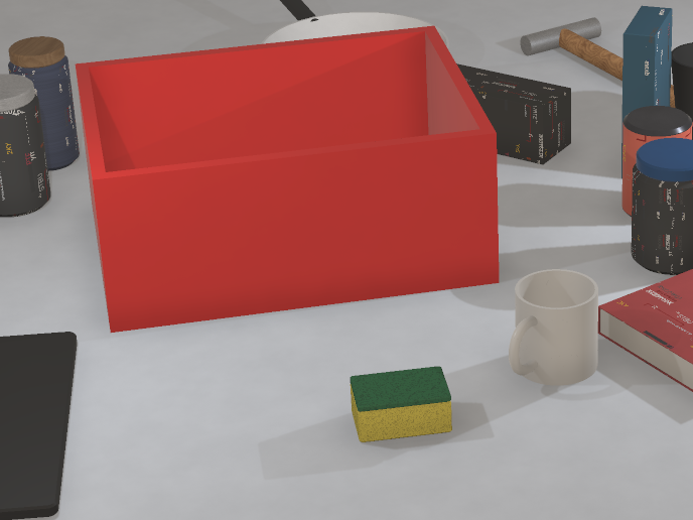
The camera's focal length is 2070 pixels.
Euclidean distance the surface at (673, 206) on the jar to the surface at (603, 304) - 0.14m
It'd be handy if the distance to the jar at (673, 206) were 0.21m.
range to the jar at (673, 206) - 2.09m
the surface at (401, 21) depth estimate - 2.7m
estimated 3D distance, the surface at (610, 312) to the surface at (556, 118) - 0.43m
